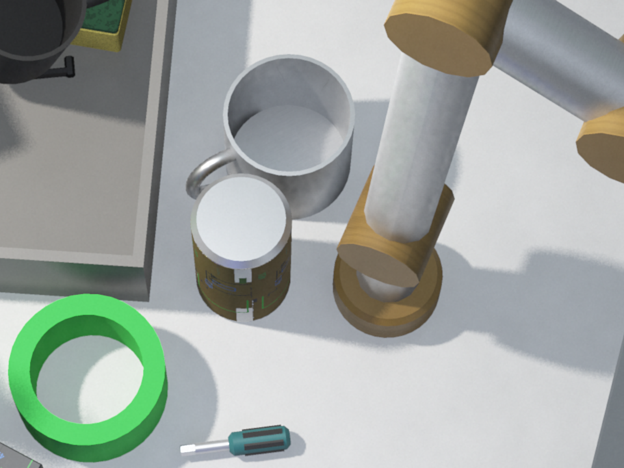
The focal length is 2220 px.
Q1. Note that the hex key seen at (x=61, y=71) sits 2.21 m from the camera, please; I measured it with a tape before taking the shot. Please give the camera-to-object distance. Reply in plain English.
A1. From what you told me, 2.21 m.

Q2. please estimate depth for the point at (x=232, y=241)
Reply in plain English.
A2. Depth: 1.99 m.

